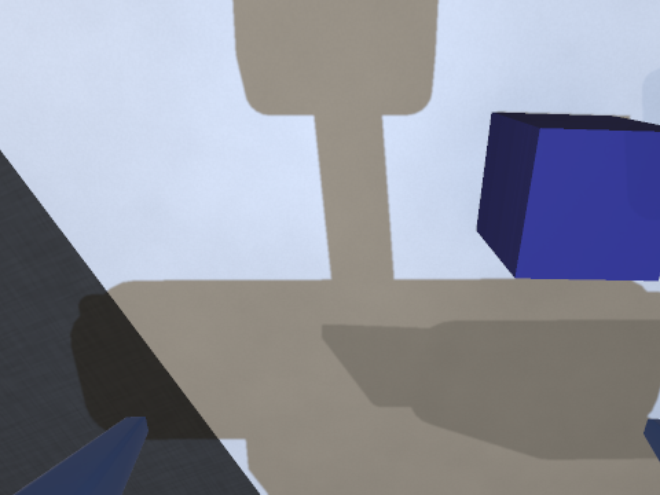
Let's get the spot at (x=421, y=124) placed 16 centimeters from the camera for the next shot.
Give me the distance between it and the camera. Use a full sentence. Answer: The camera sees the spot at (x=421, y=124) at a depth of 14 centimeters.
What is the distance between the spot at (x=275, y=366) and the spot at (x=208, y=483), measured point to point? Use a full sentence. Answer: As the crow flies, the spot at (x=275, y=366) to the spot at (x=208, y=483) is 6 centimeters.
